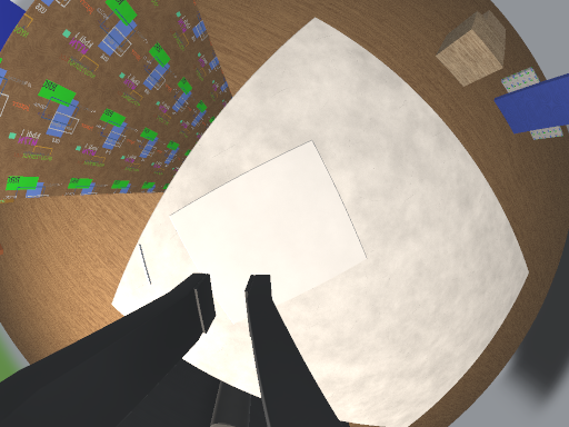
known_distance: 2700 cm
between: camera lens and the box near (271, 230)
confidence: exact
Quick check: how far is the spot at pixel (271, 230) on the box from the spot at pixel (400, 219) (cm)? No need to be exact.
about 22 cm
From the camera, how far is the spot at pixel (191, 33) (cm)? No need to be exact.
about 46 cm
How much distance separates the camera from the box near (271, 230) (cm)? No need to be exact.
I think there's been a mix-up: it looks like 21 cm, not 2700 cm.
